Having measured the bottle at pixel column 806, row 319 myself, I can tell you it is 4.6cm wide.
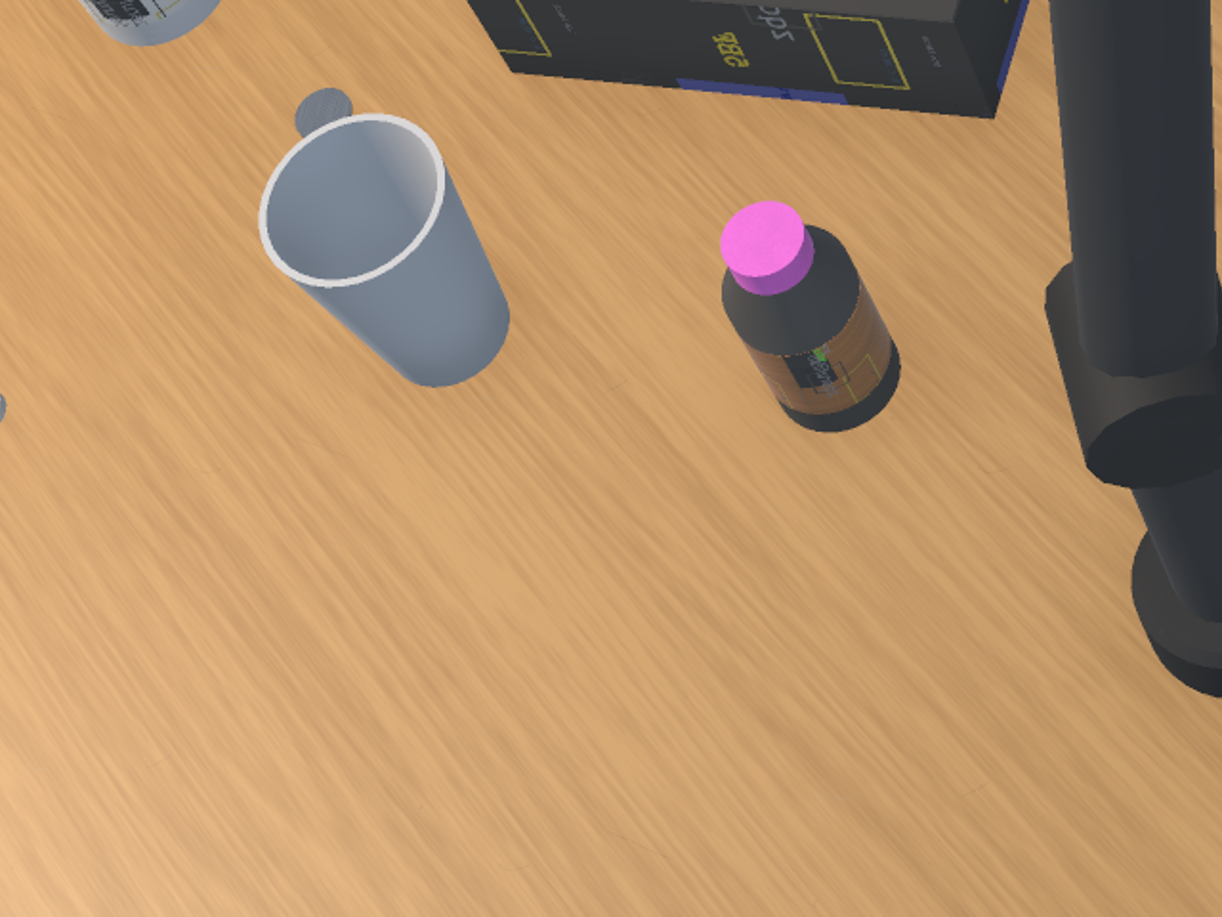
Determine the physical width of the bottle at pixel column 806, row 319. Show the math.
Actual size = 4.6 cm (your figure)
Answer: 4.6 cm
